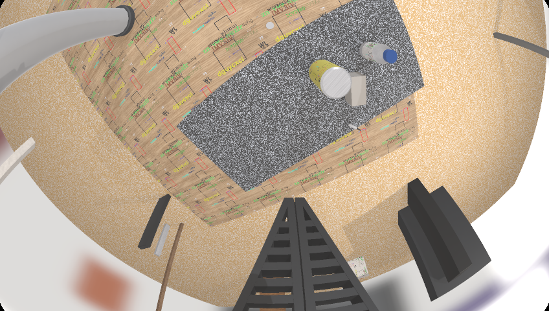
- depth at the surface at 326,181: 25.8 inches
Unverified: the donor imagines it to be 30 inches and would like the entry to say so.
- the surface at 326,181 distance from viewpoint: 25.8 inches
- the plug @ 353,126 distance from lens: 20.6 inches
